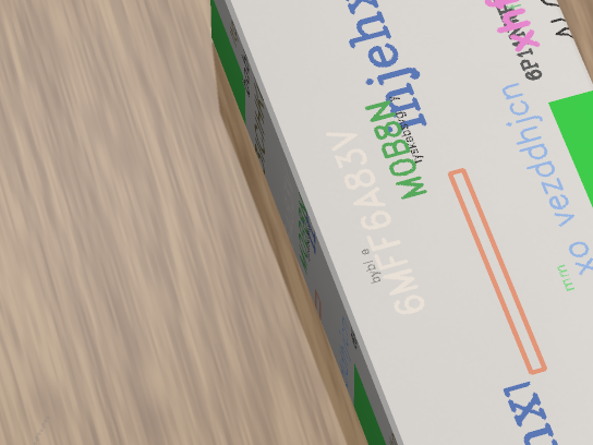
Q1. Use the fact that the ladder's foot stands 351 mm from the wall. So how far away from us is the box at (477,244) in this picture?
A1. Seen from the camera, the box at (477,244) lies at a depth of 887 mm.

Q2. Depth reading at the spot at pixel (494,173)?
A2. Along the camera's viewing axis, the spot at pixel (494,173) is 895 mm out.

